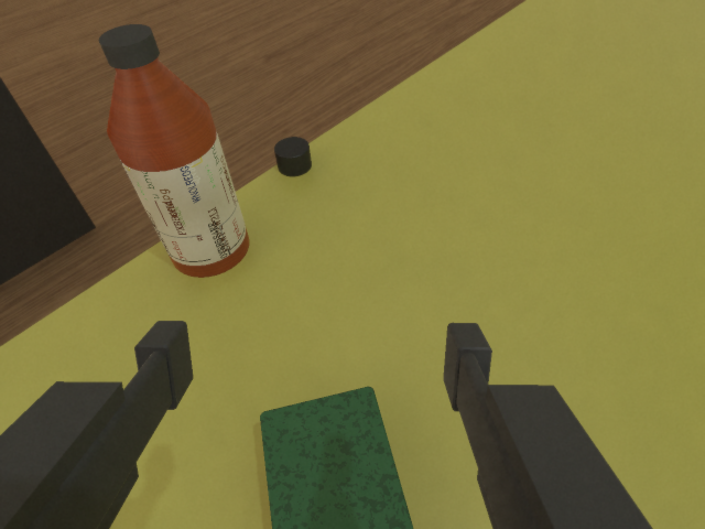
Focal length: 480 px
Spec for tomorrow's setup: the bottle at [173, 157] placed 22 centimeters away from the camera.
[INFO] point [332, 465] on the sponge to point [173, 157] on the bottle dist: 21 centimeters
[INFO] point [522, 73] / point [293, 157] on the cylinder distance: 32 centimeters
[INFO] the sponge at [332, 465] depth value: 26 centimeters
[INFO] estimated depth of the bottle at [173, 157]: 31 centimeters
